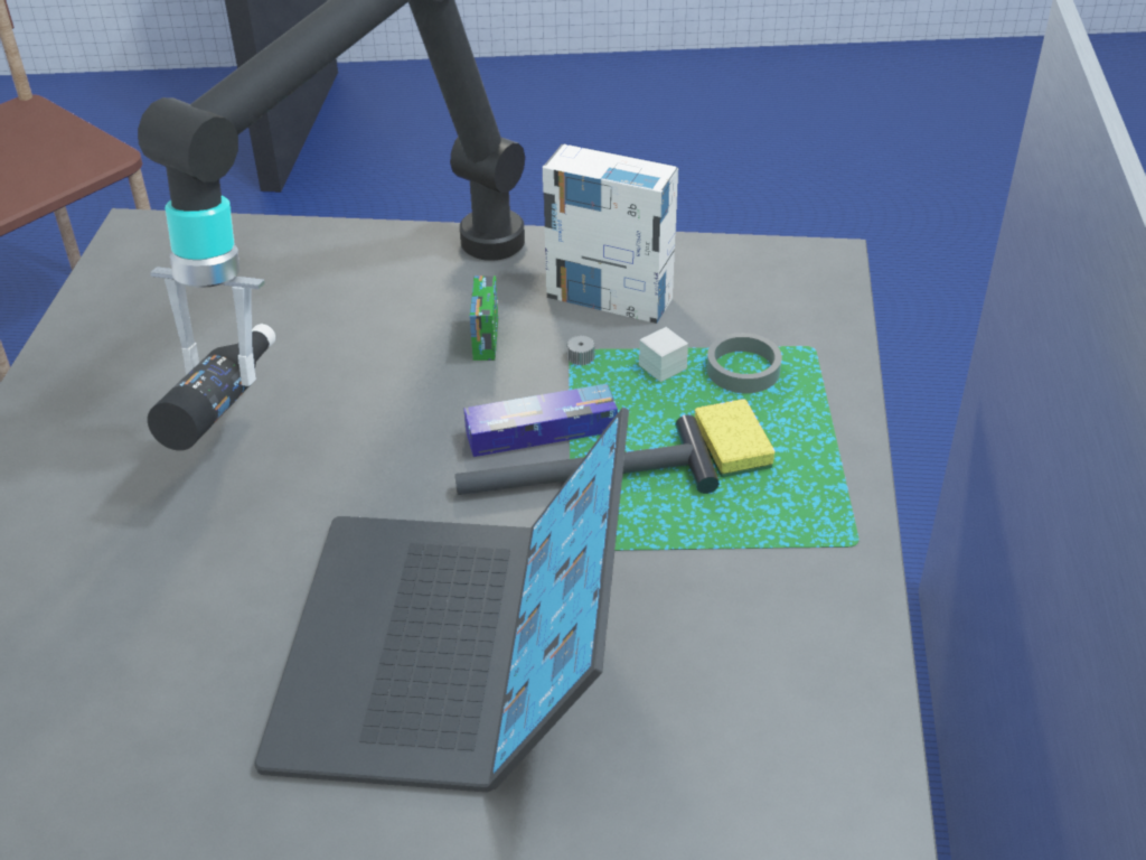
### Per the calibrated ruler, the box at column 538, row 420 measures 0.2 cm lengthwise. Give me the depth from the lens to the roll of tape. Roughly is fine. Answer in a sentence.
The camera is 1.7 m from the roll of tape.

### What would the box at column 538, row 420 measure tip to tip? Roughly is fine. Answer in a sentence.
That 0.2 cm doesn't fit this picture. I'd estimate 0.2 m.

